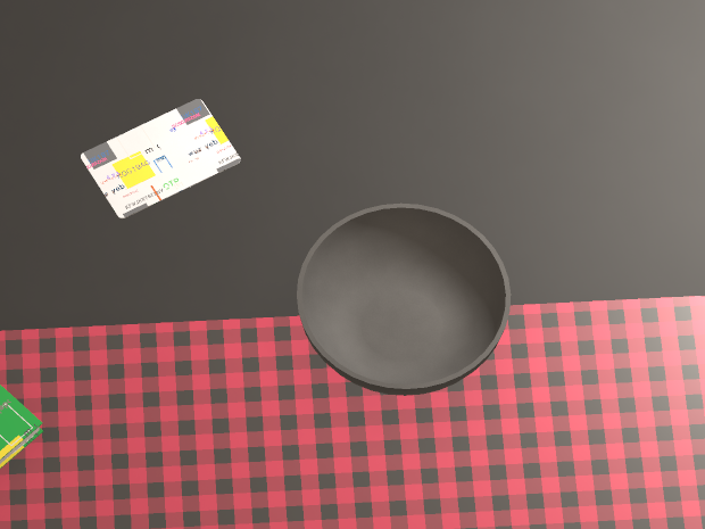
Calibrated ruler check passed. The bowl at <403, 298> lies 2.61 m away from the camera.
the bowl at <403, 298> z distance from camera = 2.61 m
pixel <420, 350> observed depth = 2.59 m
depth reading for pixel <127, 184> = 2.66 m
